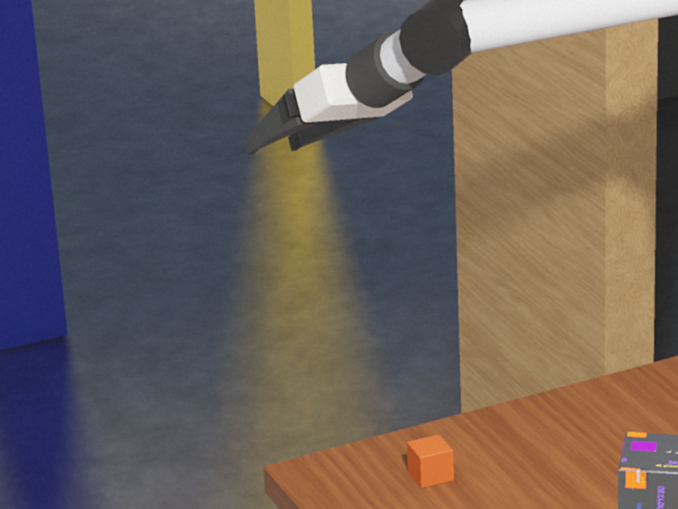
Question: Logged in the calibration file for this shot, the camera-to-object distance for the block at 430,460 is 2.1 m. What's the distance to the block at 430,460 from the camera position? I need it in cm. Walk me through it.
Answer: Depth = 210.0 cm (your figure)
Answer: 210.0 cm
